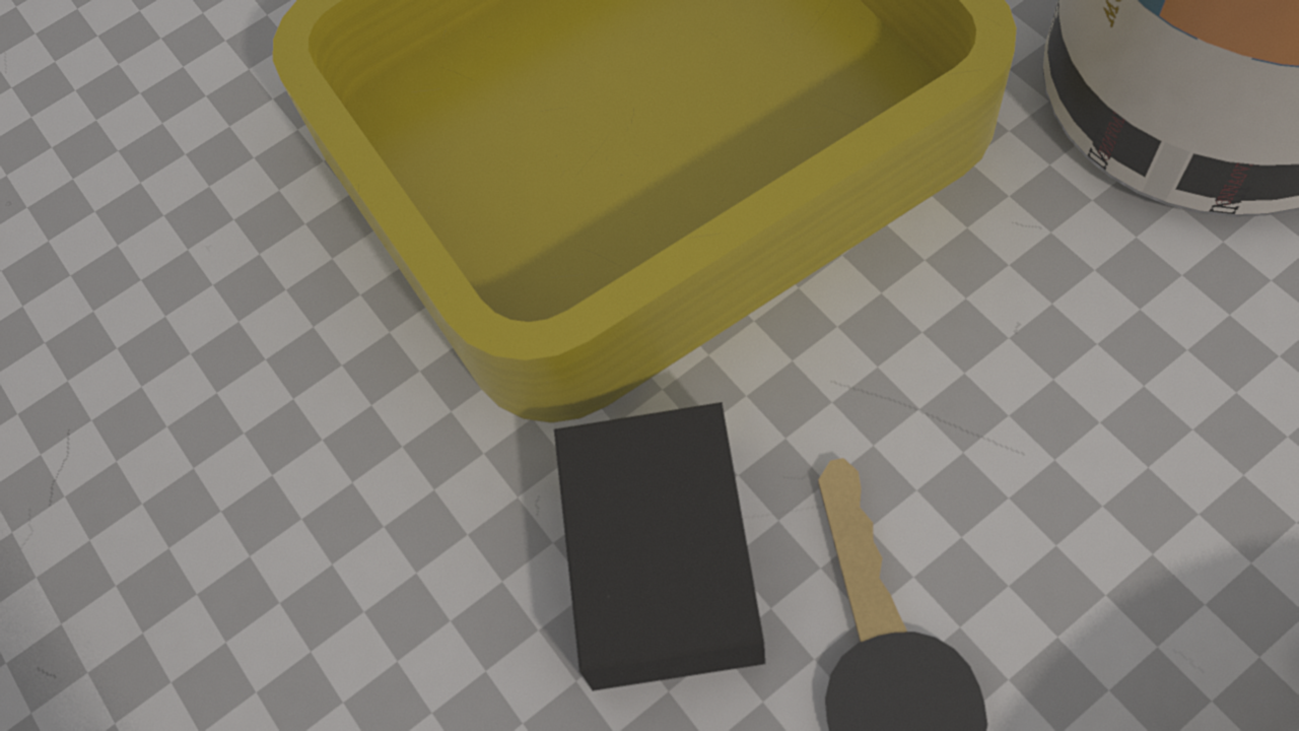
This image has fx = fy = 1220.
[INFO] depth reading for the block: 19.6 cm.
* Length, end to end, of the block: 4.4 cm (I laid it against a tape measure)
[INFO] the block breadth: 2.9 cm.
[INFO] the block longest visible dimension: 4.4 cm.
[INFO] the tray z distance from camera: 25.1 cm.
